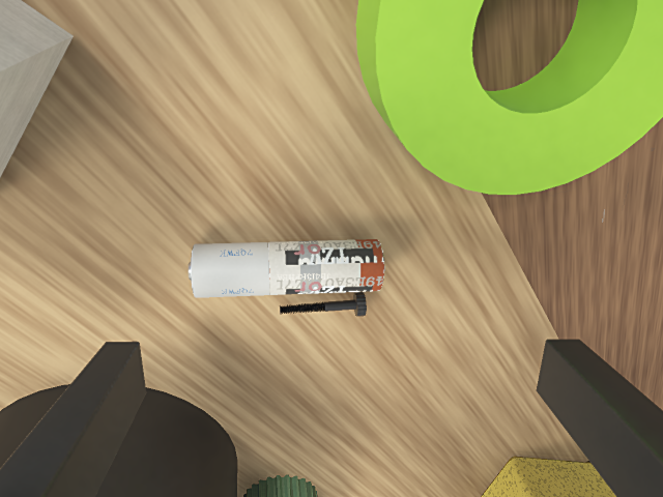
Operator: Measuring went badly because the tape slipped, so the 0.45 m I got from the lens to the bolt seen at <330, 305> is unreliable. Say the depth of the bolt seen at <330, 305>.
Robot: 0.14 m.
